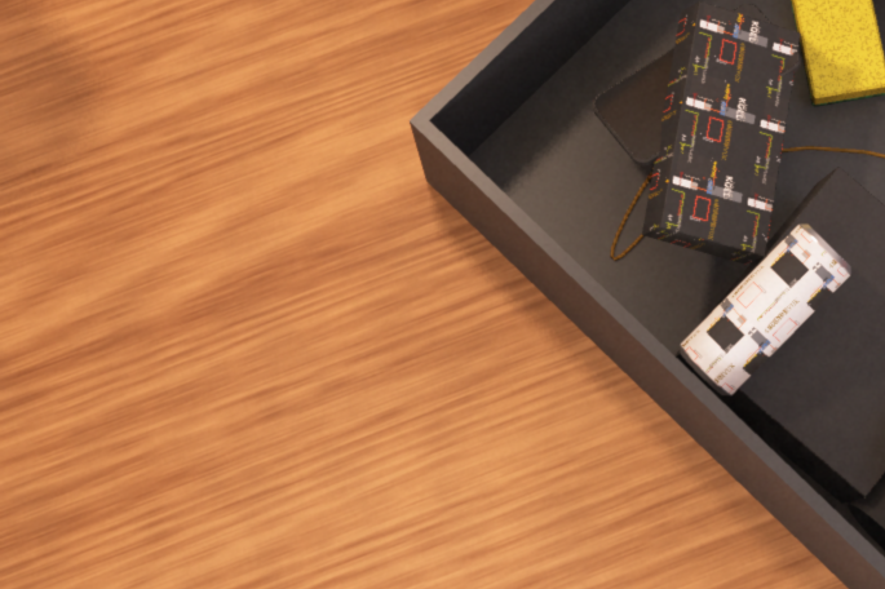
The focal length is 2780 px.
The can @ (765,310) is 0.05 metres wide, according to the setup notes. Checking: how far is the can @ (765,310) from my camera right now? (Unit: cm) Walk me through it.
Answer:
Real span = 5.0 cm (from the question)
Edge pixels: (739, 284), (789, 334)
Apparent span = sqrt((789 - 739)^2 + (334 - 284)^2) = 71 px
Depth = focal length * real span / apparent span = 2780 * 5.0 / 71 = 195.8 cm
